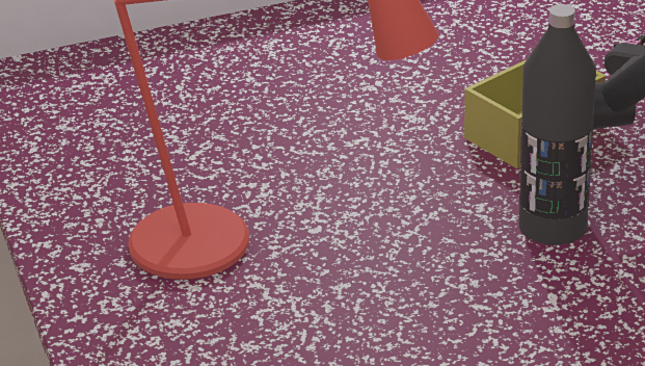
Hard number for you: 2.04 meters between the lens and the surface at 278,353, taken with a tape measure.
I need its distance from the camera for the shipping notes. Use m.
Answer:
2.04 meters.
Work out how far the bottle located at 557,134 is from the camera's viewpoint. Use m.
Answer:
2.1 meters.
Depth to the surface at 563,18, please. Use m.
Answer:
2.05 meters.
